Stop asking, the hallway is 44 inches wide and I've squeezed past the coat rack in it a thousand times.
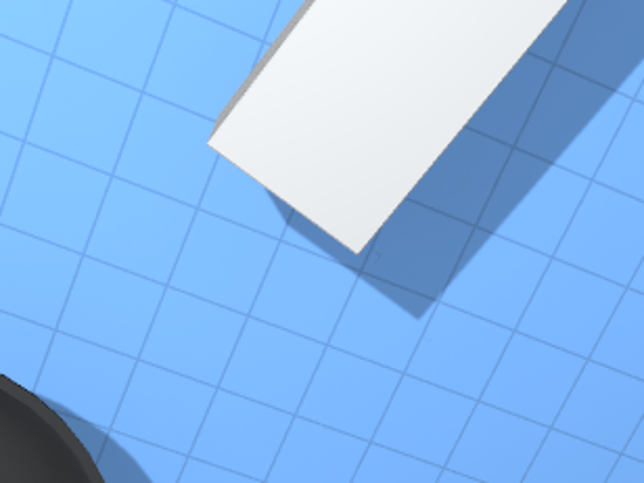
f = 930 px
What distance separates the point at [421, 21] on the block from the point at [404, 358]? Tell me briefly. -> Roughly 4 inches.
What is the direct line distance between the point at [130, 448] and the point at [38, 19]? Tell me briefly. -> ~4 inches
